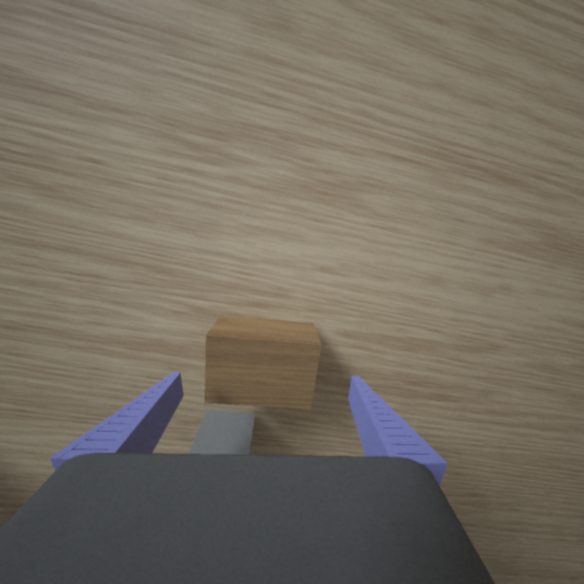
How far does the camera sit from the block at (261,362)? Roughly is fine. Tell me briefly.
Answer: Approximately 14 centimeters.
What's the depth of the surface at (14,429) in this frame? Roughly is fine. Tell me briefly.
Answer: Looks like 18 centimeters.
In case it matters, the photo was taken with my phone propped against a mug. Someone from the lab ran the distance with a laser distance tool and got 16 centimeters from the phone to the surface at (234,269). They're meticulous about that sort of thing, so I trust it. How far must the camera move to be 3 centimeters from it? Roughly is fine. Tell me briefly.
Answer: Going by the figure you gave, it's 13 centimeters.
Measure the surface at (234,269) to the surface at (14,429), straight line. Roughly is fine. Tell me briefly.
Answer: 24 centimeters
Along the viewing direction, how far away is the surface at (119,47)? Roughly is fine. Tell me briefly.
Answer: Depth: 12 centimeters.
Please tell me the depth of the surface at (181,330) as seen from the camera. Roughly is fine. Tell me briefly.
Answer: The depth is 17 centimeters.
